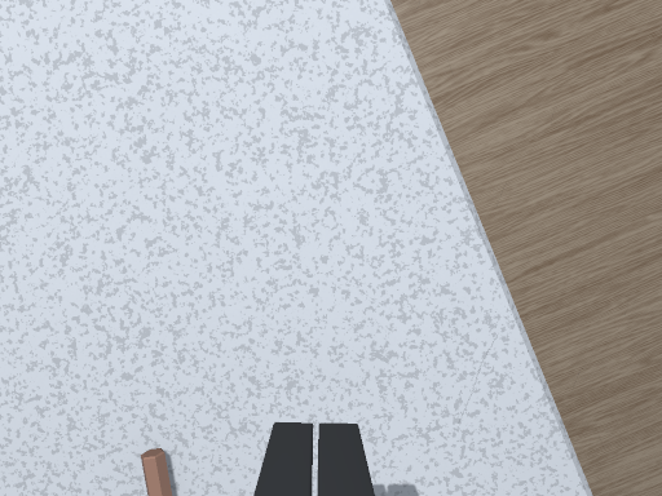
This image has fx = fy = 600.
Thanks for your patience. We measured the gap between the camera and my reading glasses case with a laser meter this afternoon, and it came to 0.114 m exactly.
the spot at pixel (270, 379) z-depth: 0.181 m
